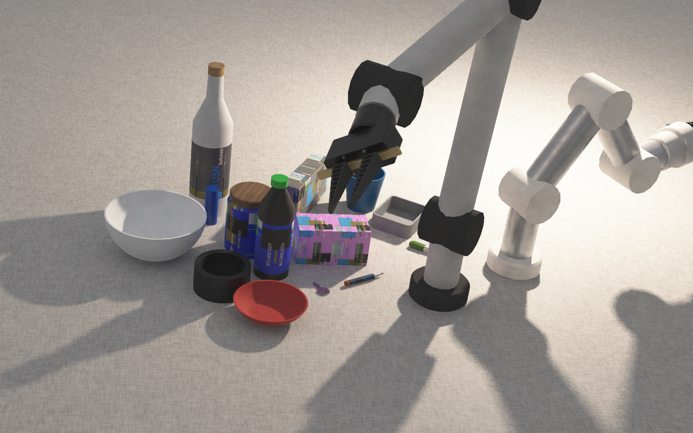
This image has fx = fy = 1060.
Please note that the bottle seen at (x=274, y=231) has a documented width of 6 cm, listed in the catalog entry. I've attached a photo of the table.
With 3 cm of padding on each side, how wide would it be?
That comes to 12 cm.
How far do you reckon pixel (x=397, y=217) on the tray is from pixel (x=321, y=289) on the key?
I get 31 cm.
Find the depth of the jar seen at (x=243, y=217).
It's 181 cm away.
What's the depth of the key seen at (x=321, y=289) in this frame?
That's 179 cm.
